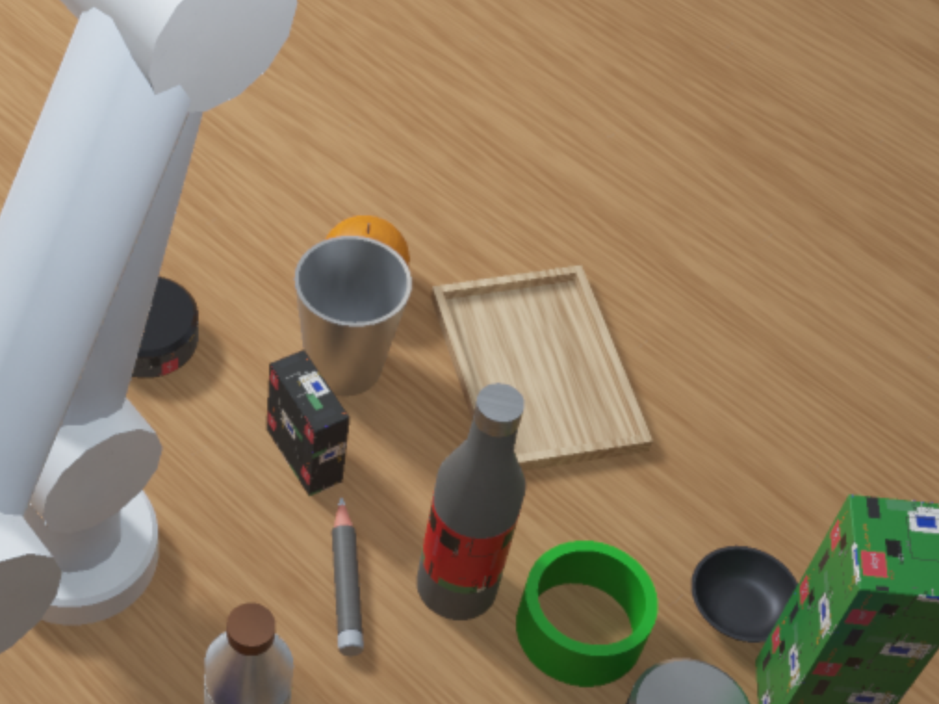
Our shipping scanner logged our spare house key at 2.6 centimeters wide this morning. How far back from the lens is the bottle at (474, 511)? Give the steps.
Real span ≈ 5.8 cm
Edges: (435, 489), (519, 512)
Span in pixels = √((519 − 435)² + (512 − 489)²) = 87 px
Focal length ≈ 1730 px
Depth = focal length × real span / span in pixels = 1730 × 5.8 / 87 = 115.3 cm
